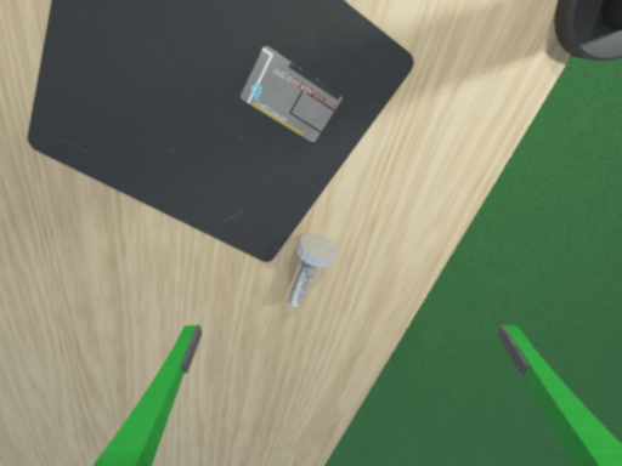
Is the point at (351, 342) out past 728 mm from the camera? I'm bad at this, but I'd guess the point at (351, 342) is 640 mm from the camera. no
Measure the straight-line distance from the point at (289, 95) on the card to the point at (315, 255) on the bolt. about 170 mm
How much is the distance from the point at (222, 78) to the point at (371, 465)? about 2368 mm
